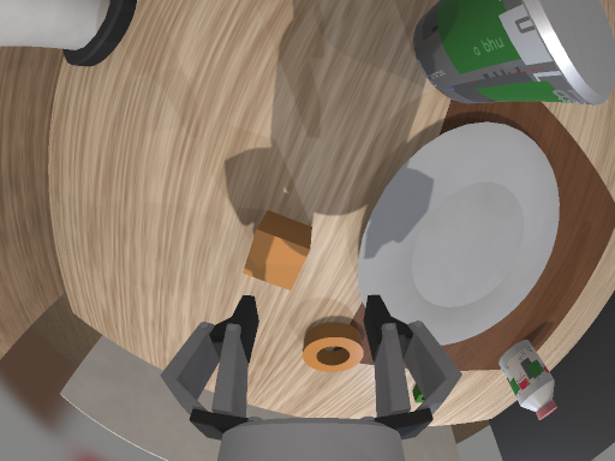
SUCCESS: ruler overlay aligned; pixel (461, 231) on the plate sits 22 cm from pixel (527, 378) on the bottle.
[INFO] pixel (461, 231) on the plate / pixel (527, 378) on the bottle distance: 22 cm
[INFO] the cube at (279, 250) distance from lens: 12.5 cm
